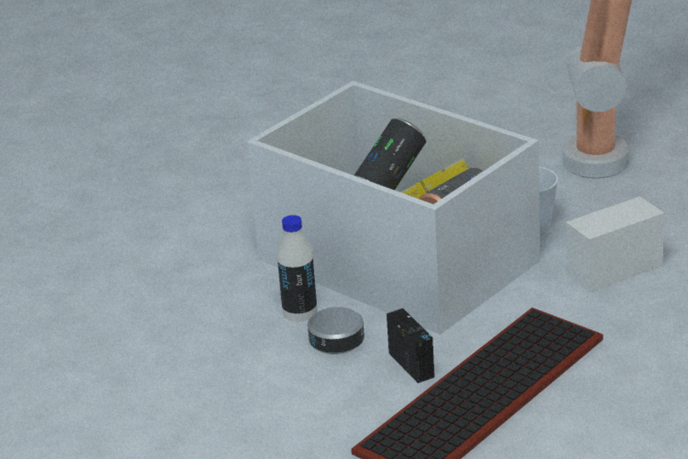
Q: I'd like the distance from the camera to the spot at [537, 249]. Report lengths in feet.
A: Approximately 9.7 feet.
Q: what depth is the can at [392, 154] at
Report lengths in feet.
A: Approximately 9.4 feet.
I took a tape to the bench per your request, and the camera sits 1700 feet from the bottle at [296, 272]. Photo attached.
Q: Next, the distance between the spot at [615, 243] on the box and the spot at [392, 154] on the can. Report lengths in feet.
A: Approximately 1.2 feet.
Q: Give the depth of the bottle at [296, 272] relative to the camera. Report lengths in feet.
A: Roughly 9.2 feet. The 1700 feet figure must have the wrong number or unit.
